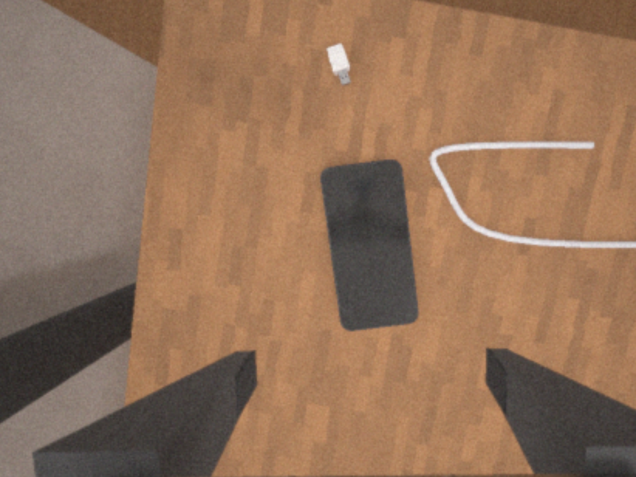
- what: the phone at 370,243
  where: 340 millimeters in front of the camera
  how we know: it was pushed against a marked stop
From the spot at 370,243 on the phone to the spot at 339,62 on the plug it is 162 millimeters.
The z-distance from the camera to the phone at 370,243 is 340 millimeters.
